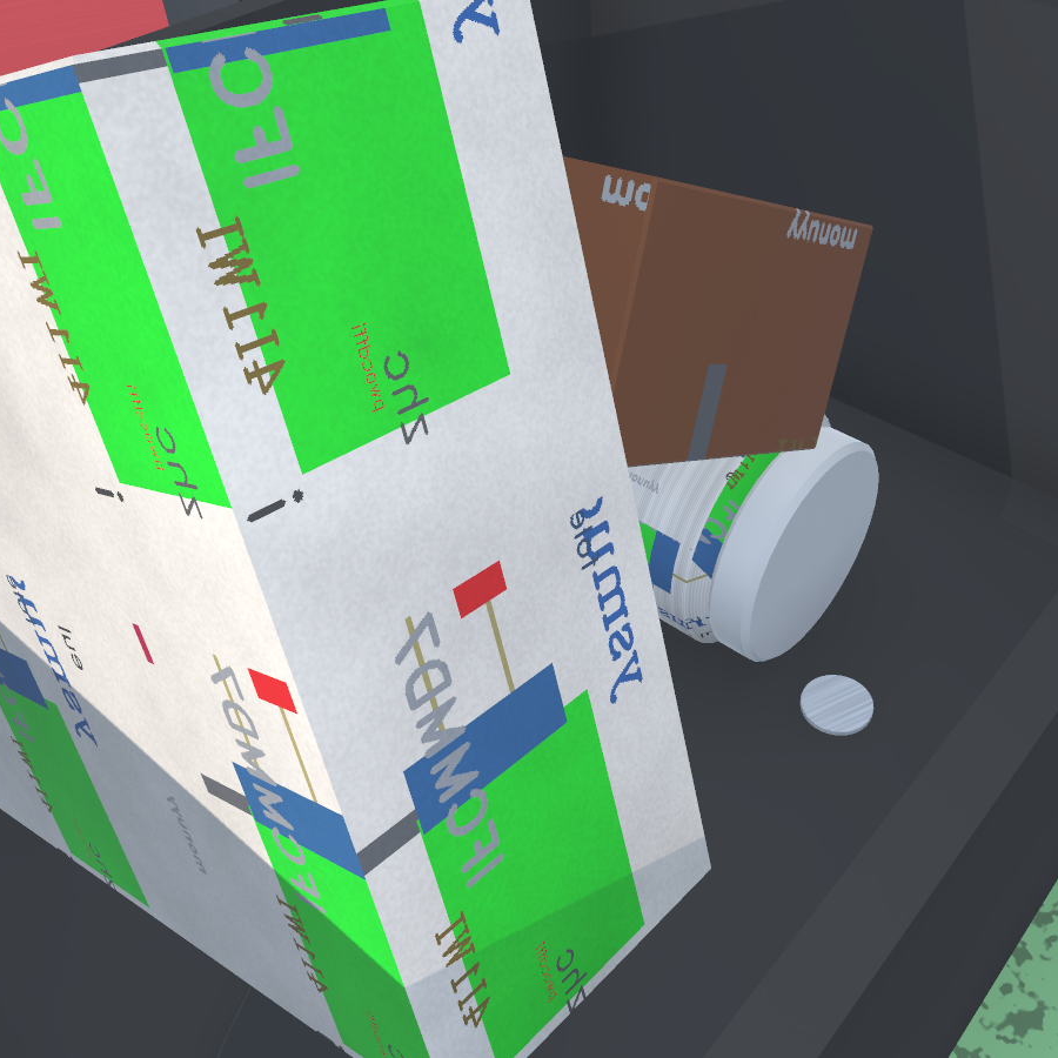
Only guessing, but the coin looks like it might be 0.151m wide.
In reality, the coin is 0.022m wide.
